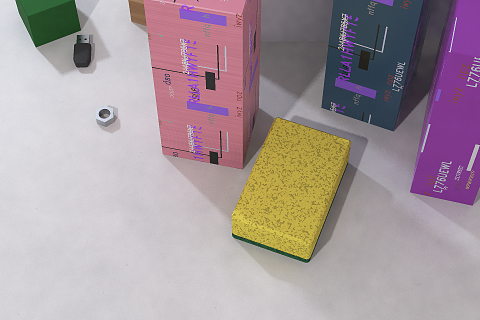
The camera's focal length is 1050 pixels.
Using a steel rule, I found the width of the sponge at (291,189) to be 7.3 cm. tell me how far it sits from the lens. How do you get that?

True size = 7.3 cm (your figure)
Edge pixels: (250, 172), (331, 204)
Size in the image = sqrt((331 - 250)^2 + (204 - 172)^2) = 87 px
Distance = focal length * true size / size in the image = 1050 * 7.3 / 87 = 88.1 cm
